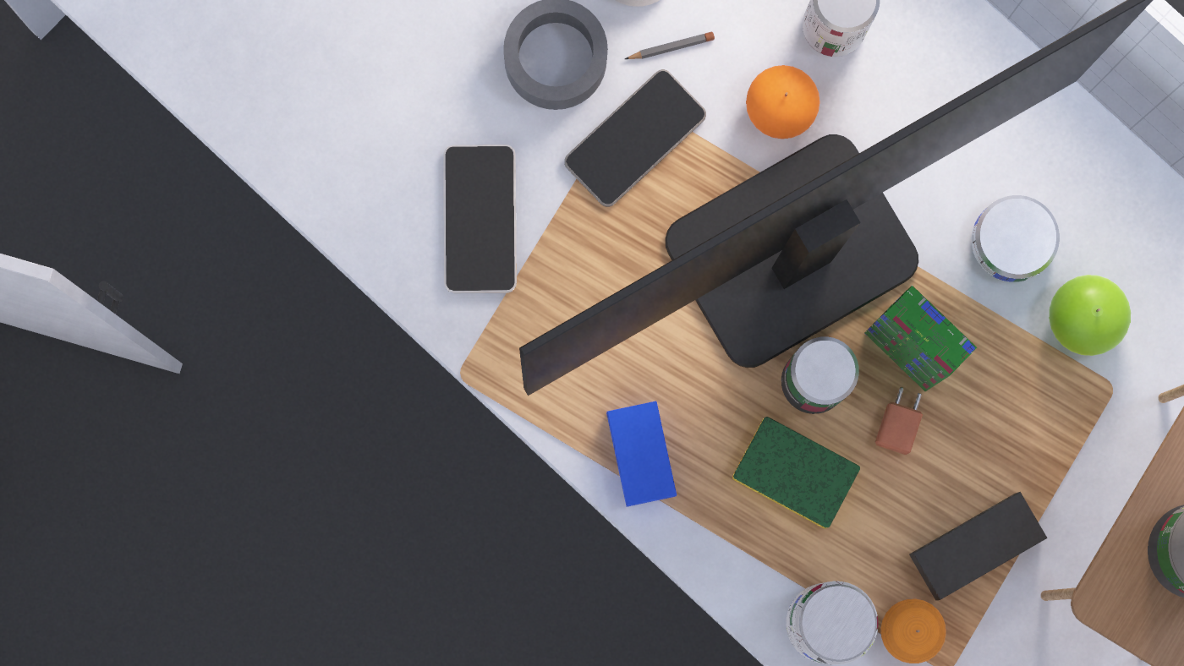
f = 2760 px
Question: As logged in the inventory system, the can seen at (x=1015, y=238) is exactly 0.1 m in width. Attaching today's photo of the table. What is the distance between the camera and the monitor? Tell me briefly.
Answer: 2.8 m from the camera.

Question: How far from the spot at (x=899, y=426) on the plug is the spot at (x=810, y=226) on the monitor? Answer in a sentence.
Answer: It comes to 0.4 m.

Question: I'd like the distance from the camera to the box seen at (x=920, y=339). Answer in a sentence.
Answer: That's 2.9 m.

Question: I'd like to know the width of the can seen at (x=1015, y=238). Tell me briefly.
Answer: 0.1 m

